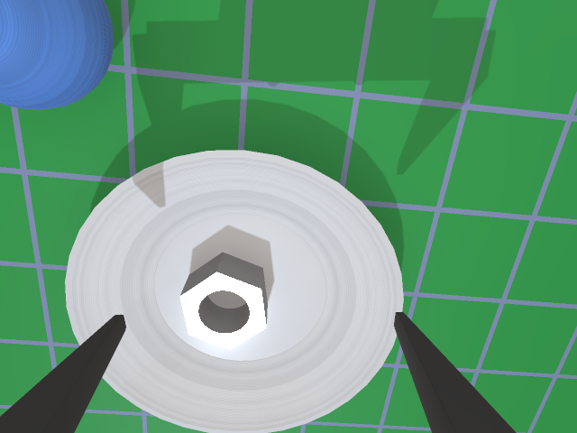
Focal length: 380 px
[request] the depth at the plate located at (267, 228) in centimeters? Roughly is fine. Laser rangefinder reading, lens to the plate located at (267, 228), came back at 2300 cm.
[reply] 2300 cm can't be right. It looks like about 19 cm.
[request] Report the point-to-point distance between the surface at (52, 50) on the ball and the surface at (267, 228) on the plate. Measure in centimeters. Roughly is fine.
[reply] That's roughly 11 cm.
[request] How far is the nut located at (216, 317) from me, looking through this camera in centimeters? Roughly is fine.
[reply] Estimated at 19 cm.
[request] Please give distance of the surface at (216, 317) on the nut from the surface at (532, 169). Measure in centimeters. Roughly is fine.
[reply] About 17 cm apart.
